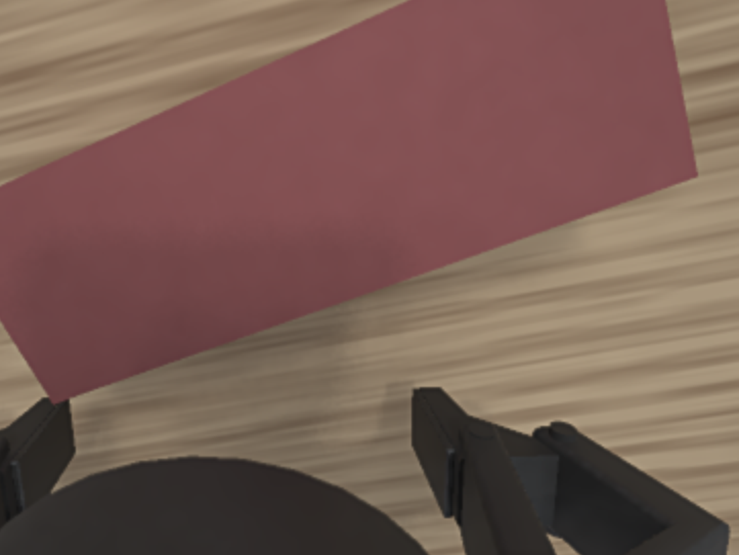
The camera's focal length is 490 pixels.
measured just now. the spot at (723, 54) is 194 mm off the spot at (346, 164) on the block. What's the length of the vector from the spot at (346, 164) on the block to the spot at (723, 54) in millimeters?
194 mm
